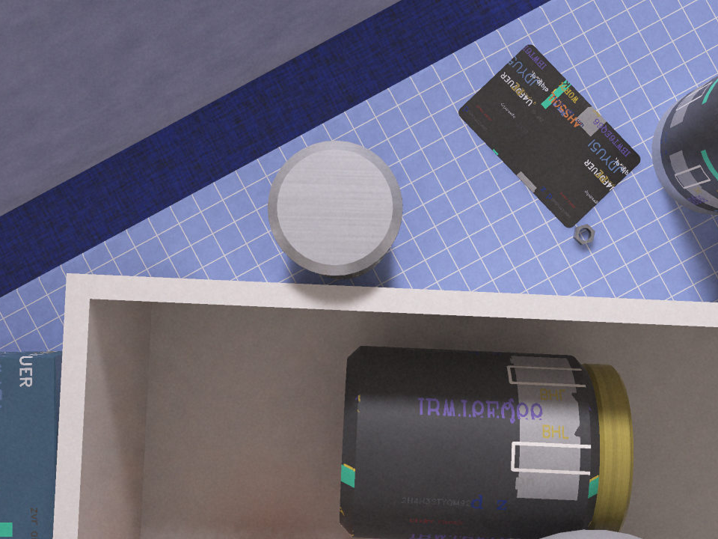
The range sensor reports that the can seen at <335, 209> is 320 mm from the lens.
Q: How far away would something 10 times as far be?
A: 3200 mm
